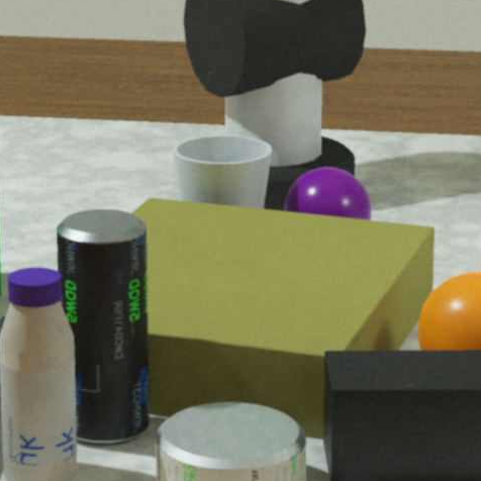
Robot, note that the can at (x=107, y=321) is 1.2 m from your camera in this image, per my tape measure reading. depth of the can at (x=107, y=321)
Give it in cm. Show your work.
Depth = 120.0 cm, as given
So the depth is 120.0 cm.
